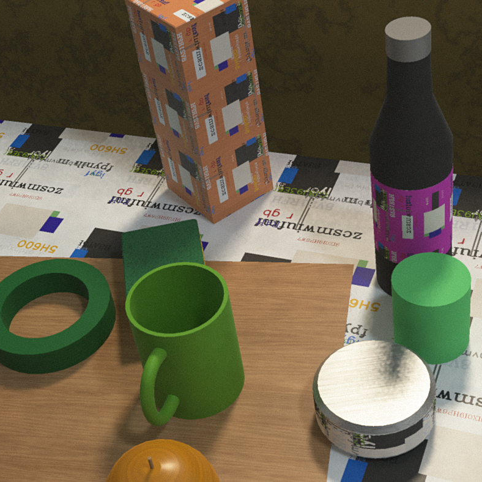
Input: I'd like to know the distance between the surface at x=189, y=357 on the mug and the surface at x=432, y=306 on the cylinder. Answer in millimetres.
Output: 176
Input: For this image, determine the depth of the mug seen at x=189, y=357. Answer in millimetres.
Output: 701
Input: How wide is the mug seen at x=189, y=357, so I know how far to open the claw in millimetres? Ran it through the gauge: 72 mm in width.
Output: 72
